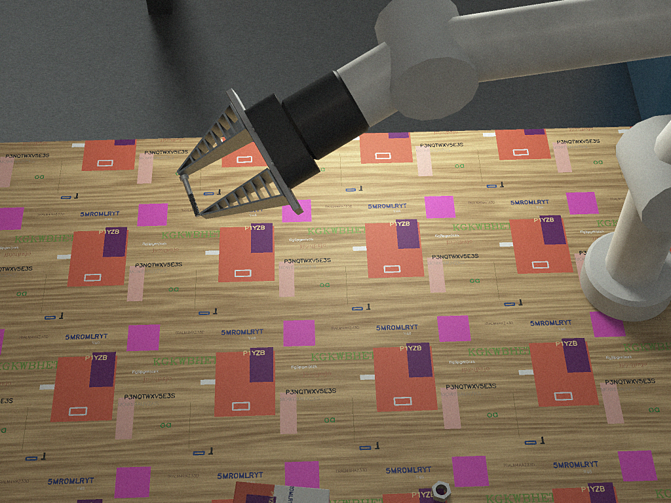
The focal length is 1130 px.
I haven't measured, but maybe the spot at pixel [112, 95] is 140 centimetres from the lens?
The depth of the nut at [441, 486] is 103.8 centimetres.
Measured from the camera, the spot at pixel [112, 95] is 257.3 centimetres away.
